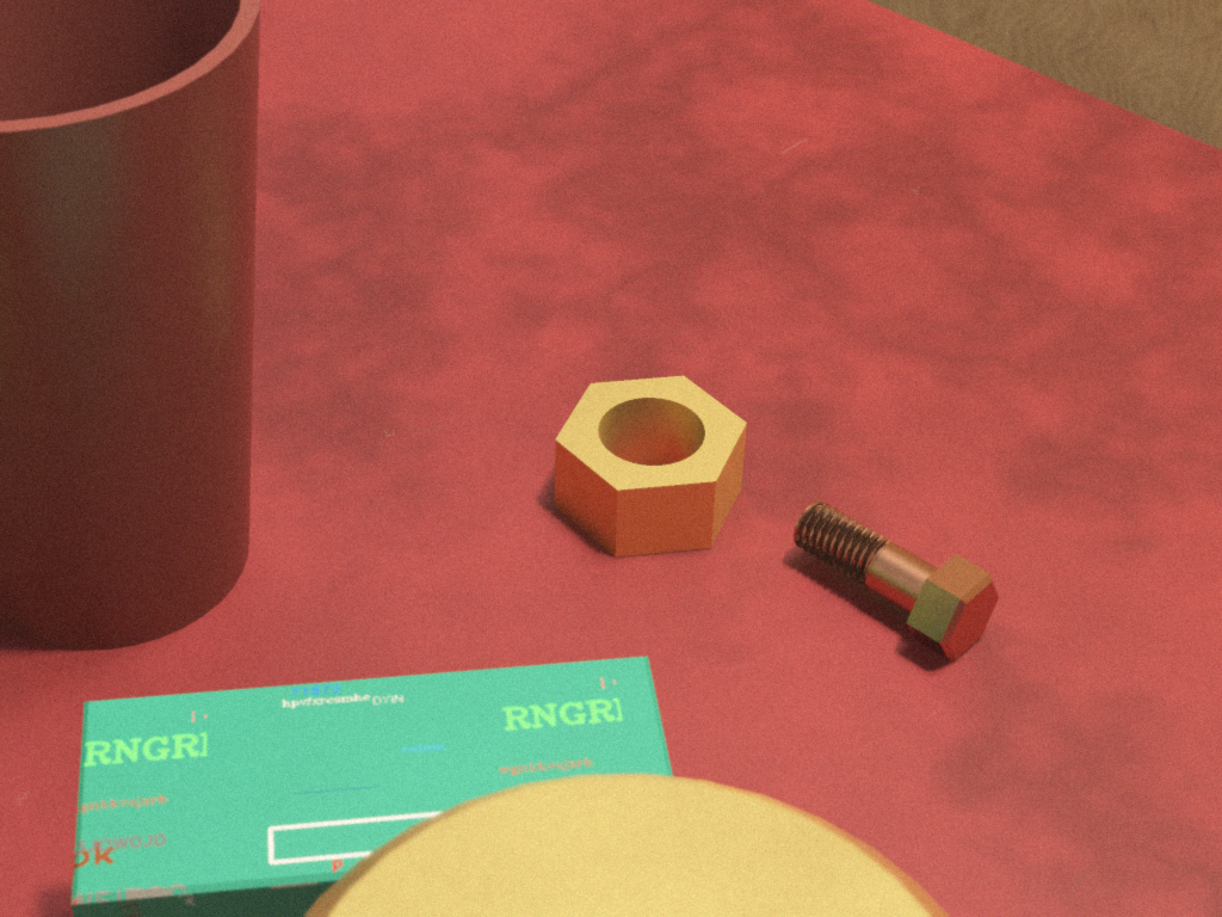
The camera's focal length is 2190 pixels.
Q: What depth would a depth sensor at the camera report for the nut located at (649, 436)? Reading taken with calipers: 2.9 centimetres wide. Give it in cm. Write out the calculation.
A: True size = 2.9 cm (from the question)
Edges: (555, 466), (742, 466)
Size in pixels = 742 − 555 = 187 px
Distance = focal length × true size / size in pixels = 2190 × 2.9 / 187 = 34.0 cm
